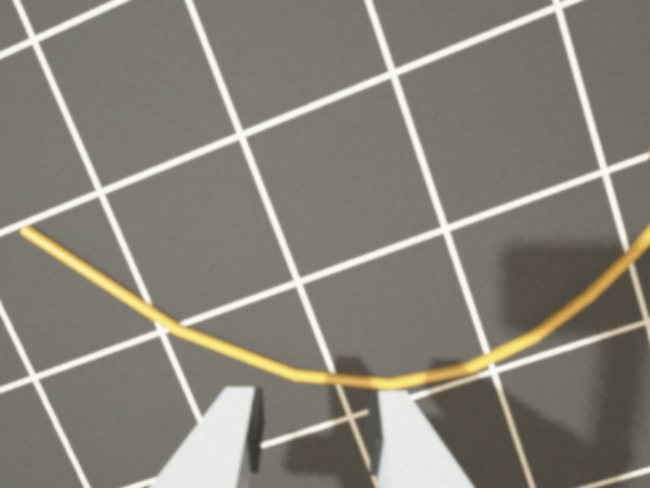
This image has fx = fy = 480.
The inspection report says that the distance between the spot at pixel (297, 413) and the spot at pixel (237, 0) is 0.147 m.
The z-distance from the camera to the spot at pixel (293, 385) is 0.179 m.
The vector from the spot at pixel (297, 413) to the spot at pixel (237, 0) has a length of 0.147 m.
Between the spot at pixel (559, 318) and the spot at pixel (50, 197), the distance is 0.186 m.
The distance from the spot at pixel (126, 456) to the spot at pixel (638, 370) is 0.195 m.
